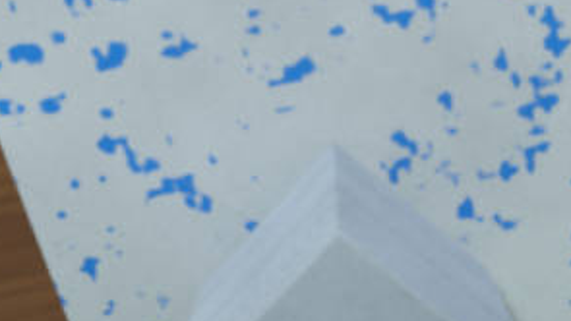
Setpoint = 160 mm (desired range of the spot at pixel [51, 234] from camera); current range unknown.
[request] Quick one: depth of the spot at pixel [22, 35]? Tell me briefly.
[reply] 121 mm.
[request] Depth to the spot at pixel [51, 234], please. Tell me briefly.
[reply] That's 132 mm.
